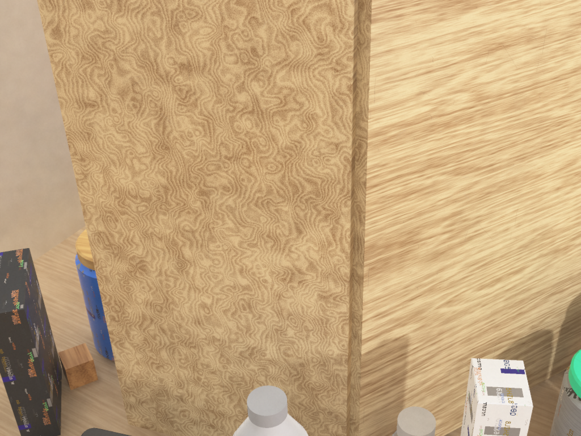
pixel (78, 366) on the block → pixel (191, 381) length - 16.5 centimetres.
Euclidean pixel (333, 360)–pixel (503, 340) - 18.6 centimetres.
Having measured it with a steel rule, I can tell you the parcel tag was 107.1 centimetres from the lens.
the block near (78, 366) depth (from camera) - 79.1 centimetres.
